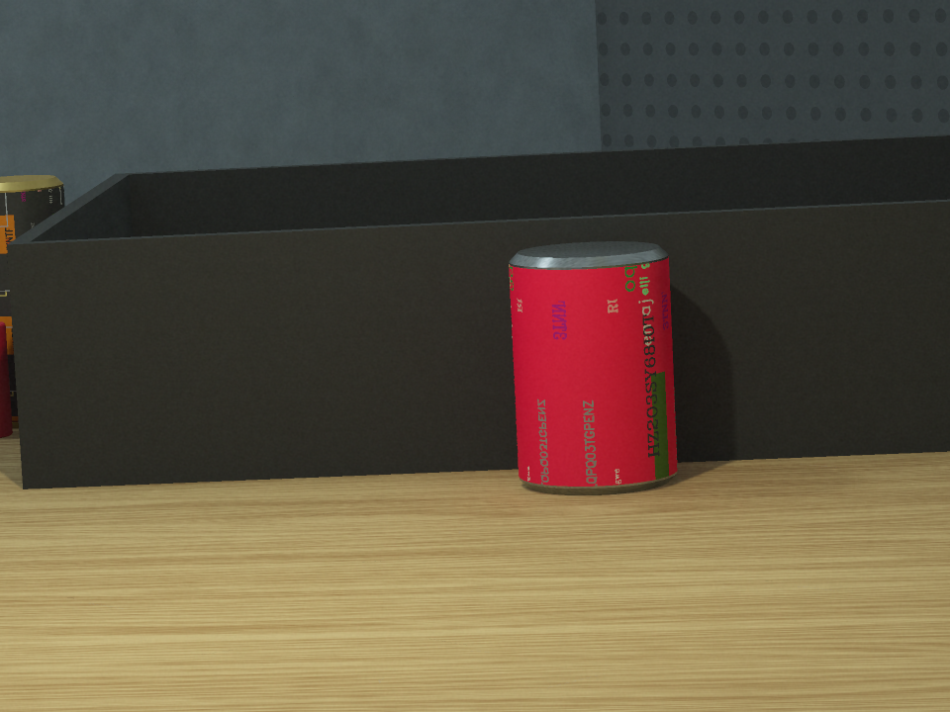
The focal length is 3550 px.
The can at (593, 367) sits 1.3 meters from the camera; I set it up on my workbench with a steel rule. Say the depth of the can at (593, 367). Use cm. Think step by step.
Depth = 130.0 cm, as given
No estimate is needed, so the answer is 130.0 cm.
